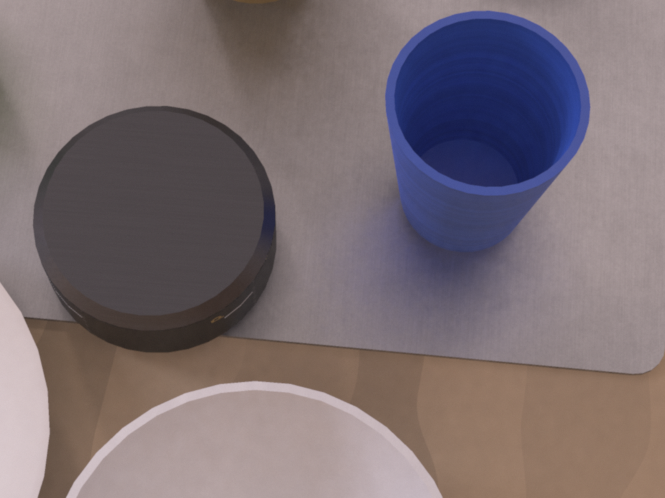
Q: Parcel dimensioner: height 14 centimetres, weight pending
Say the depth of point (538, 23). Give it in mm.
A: 596 mm.
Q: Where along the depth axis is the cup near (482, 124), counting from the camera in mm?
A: 563 mm.
